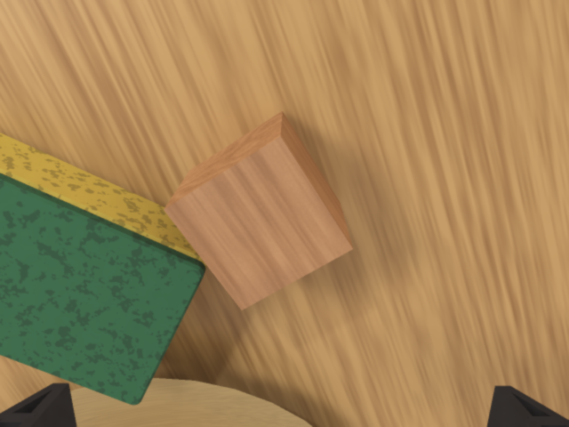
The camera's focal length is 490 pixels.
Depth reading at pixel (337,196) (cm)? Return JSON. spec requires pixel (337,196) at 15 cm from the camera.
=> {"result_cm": 20.6}
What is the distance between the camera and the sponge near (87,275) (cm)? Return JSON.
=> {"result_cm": 17.9}
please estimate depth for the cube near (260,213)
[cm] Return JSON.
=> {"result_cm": 16}
